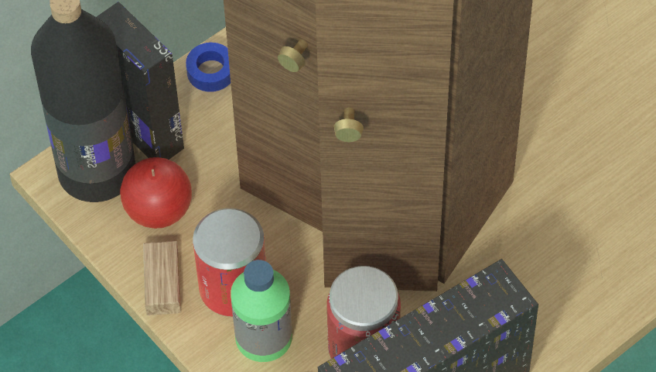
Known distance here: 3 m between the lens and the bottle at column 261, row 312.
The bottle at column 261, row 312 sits 3 m from the camera.
